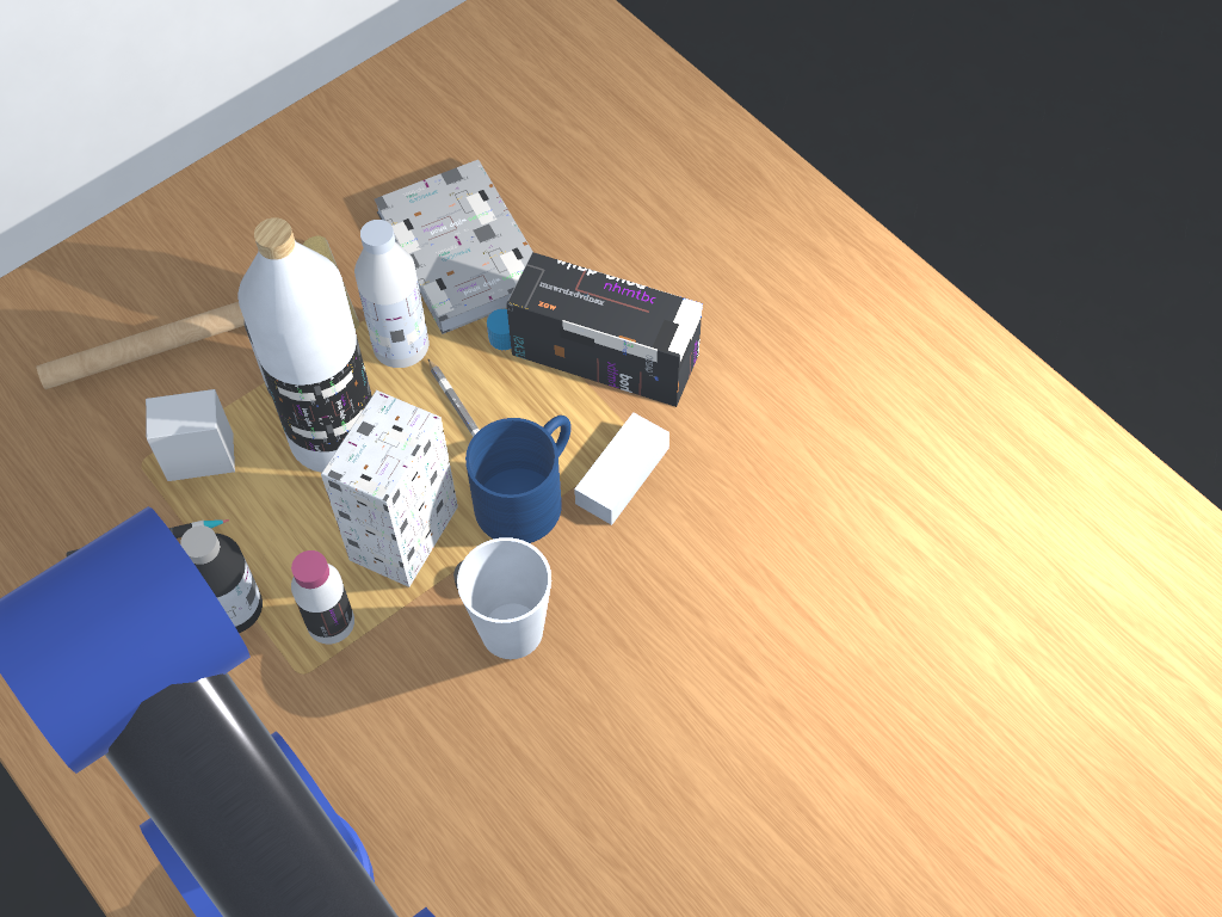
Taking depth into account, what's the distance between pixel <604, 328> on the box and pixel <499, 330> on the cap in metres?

0.13 meters

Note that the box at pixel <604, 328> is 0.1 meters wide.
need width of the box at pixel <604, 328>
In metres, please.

0.1 meters

